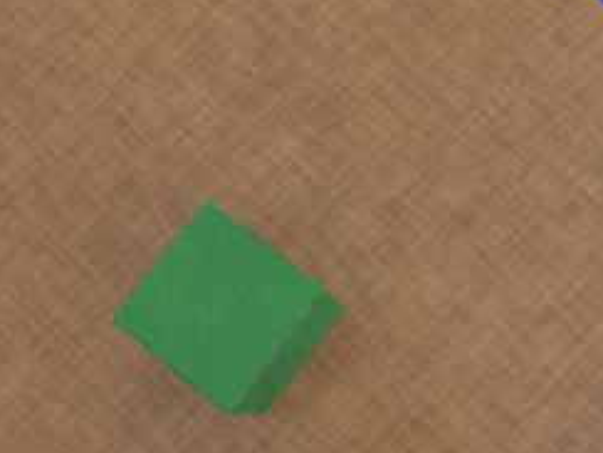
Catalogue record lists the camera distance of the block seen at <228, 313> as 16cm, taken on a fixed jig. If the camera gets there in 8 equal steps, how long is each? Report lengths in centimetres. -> 2 cm
